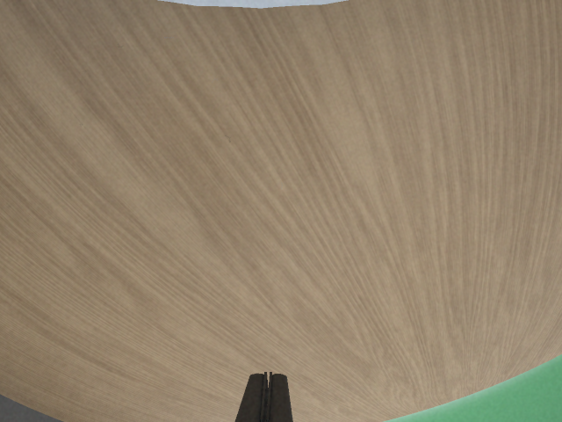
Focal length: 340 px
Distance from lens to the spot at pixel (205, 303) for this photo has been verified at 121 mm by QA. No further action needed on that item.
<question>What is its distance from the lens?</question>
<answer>121 mm</answer>
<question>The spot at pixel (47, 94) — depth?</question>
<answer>62 mm</answer>
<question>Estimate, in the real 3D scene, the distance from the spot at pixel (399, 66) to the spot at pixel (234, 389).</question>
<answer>200 mm</answer>
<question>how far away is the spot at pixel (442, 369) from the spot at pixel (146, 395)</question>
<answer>212 mm</answer>
